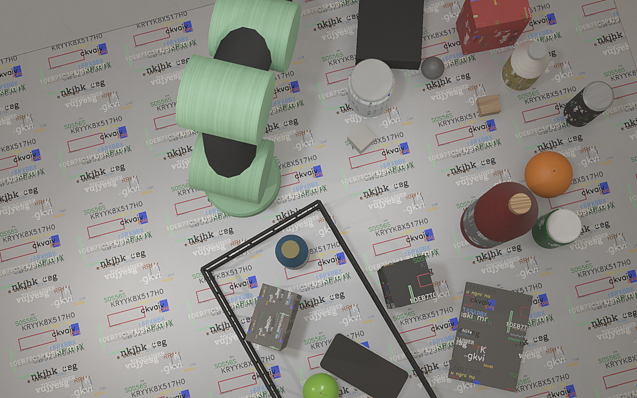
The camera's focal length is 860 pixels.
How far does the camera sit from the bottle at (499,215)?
roughly 4.2 ft
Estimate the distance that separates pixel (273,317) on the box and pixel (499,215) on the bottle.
roughly 1.3 ft
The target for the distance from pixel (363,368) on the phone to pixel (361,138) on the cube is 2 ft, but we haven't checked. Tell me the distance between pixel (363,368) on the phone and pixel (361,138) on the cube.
roughly 1.3 ft
